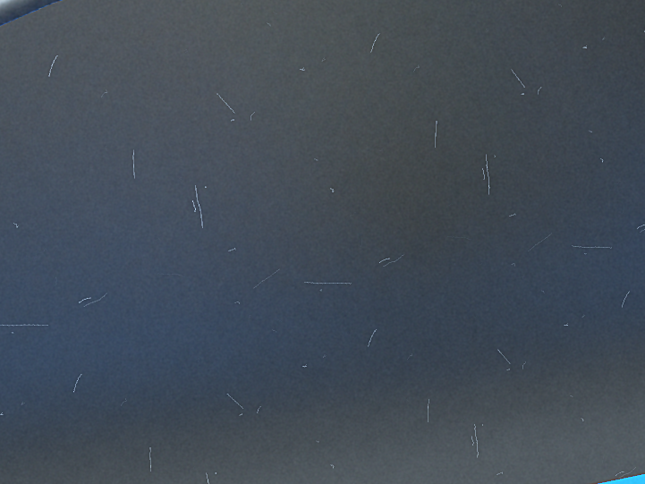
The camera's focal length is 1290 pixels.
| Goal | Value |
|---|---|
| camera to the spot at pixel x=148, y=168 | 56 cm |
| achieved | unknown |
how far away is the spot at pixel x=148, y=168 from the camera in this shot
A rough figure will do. 37 cm
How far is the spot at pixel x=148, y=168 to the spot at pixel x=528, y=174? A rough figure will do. 12 cm
